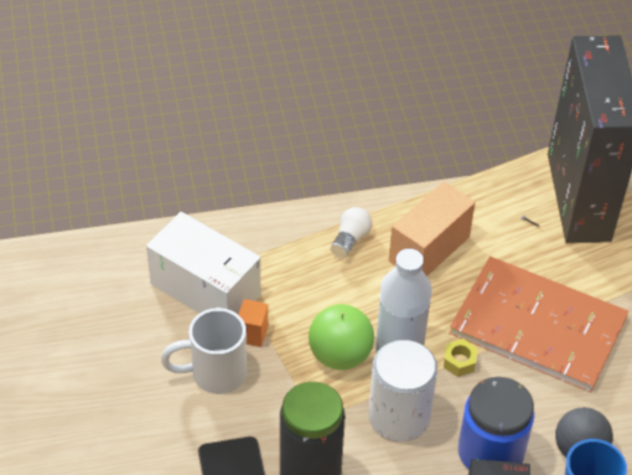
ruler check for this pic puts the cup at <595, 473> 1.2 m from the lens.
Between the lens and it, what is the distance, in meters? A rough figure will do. 1.2 m
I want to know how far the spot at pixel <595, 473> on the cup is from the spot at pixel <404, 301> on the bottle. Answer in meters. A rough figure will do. 0.2 m
